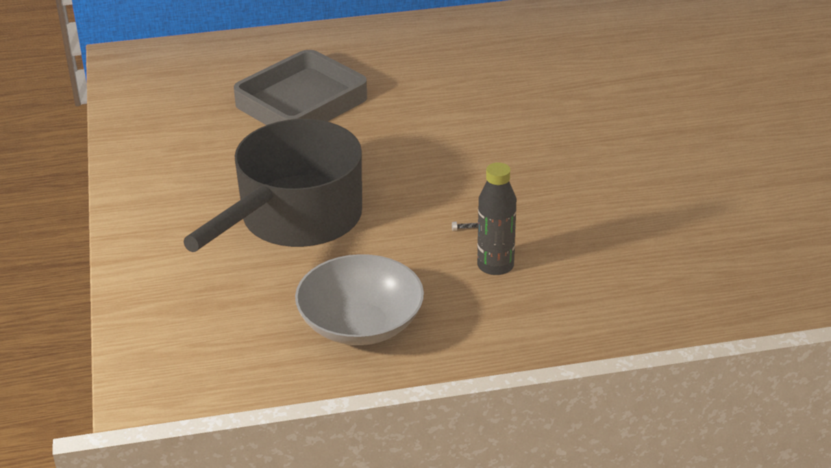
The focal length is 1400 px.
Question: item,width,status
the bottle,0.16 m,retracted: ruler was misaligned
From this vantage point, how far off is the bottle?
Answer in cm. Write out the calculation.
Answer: Real span: about 4.7 cm
Endpoints: (477, 218), (515, 219)
Apparent span = sqrt((515 - 477)^2 + (219 - 218)^2) = 38 px
Depth = focal length * real span / apparent span = 1400 * 4.7 / 38 = 173.2 cm
